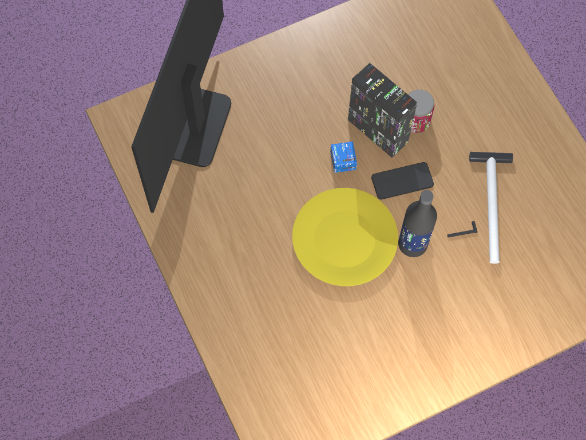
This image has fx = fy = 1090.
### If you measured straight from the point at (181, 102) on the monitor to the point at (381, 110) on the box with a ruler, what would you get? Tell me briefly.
Around 1.6 ft, point to point.

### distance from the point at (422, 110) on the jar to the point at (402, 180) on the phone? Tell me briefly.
Roughly 0.6 ft in a straight line.

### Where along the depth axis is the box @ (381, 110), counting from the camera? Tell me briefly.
About 8.9 ft.

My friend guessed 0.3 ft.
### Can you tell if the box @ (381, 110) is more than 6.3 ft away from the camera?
Yes

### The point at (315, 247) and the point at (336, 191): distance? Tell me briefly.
Estimated: 0.5 ft.

